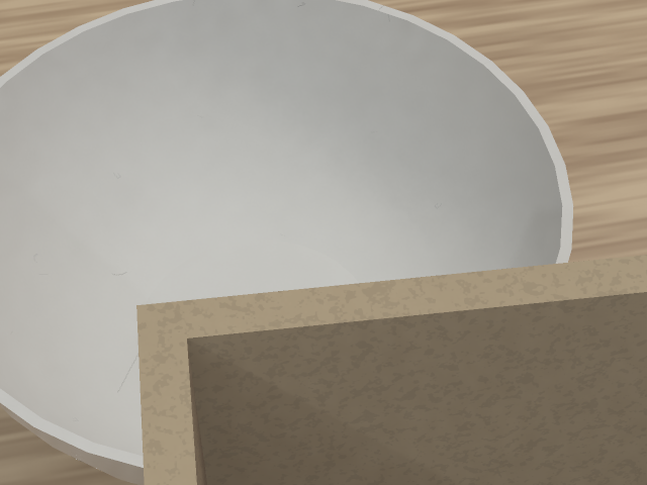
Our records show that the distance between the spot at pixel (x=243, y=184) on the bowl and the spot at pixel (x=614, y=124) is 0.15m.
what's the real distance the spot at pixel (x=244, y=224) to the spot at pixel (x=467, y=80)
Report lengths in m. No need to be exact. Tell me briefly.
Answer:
Straight line: 0.1m.
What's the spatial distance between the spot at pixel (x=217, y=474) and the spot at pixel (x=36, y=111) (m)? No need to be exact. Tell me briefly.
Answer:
0.23m
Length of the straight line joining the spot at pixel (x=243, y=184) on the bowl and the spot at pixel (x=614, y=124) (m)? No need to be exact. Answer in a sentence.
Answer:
The stated value is 0.15m.
